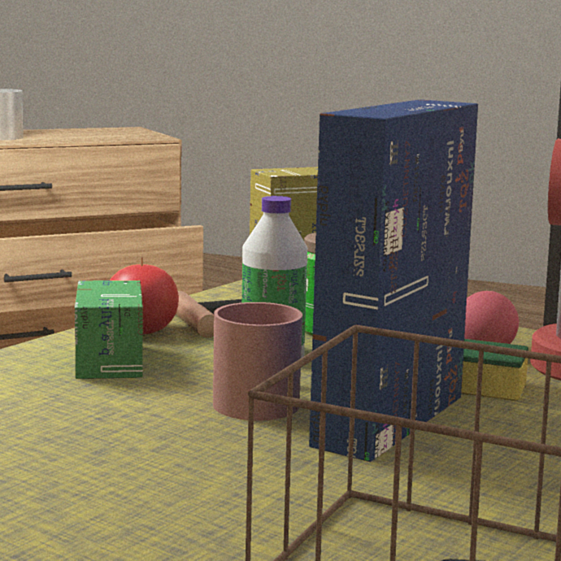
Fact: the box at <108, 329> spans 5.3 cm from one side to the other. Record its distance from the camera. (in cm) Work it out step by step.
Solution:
Physical span = 5.3 cm (your figure)
Opposite edges: (75, 329), (141, 329)
Span in pixels = 141 - 75 = 66 px
Focal length: about 1160 px
Distance = focal length * physical span / span in pixels = 1160 * 5.3 / 66 = 93.2 cm
